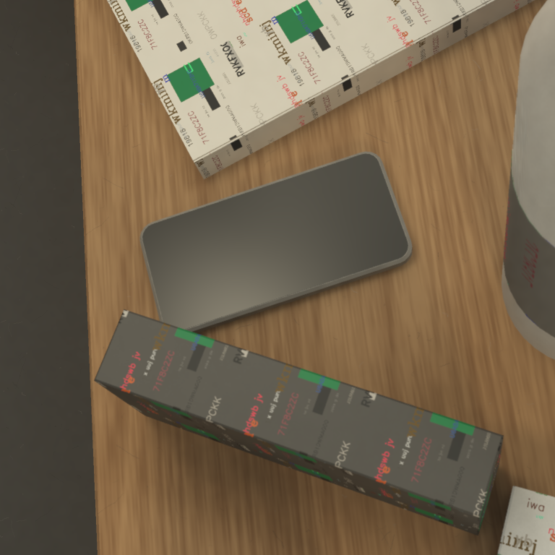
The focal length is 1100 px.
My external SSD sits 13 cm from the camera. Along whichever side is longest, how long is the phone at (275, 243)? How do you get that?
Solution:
Depth ≈ 59.4 cm
Opposite edges: (151, 285), (397, 203)
Apparent span = √((397 − 151)² + (285 − 203)²) = 259 px
Physical span = depth × apparent span / focal length = 59.4 × 259 / 1100 = 14.0 cm
